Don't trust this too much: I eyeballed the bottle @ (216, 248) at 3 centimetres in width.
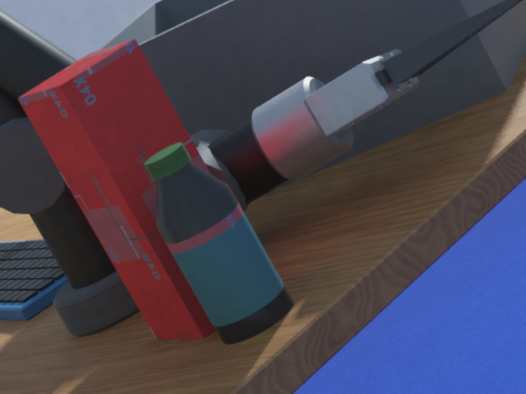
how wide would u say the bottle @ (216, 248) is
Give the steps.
Depth ≈ 130.9 cm
Edges: (176, 261), (248, 220)
Size in the image = sqrt((248 - 176)^2 + (261 - 220)^2) = 83 px
Focal length ≈ 1890 px
True size = depth * size in the image / focal length = 130.9 * 83 / 1890 = 5.7 cm
